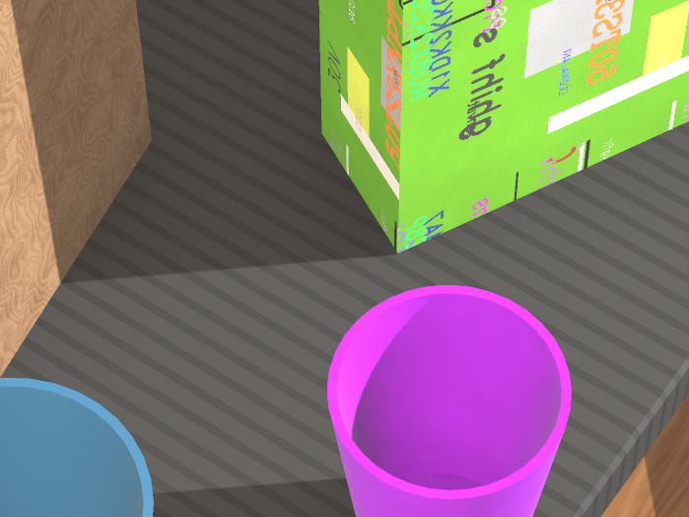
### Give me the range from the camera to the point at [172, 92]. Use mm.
1029 millimetres.

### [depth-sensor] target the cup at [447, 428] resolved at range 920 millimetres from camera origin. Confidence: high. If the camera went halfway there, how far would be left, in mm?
460 millimetres.

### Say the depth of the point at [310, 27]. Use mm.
1044 millimetres.

